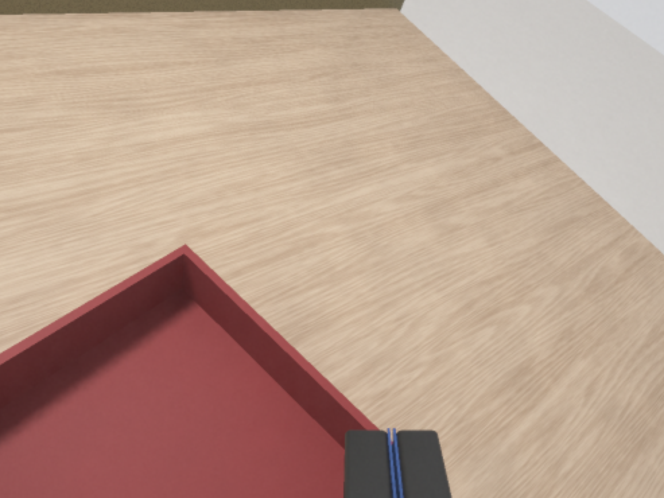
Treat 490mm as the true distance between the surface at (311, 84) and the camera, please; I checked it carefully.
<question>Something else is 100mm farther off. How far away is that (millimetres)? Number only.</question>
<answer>590</answer>
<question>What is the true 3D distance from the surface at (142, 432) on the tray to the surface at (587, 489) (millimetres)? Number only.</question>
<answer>280</answer>
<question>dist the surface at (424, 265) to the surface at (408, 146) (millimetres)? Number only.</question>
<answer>154</answer>
